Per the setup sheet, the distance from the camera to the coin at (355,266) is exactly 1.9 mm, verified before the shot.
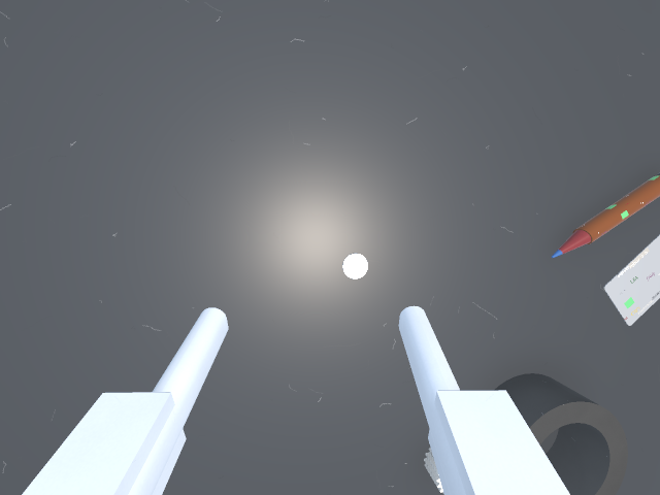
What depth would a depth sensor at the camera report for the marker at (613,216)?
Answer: Its depth is about 279 mm.
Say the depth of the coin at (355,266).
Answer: About 259 mm, going by the photo. Is 1.9 mm a typo?
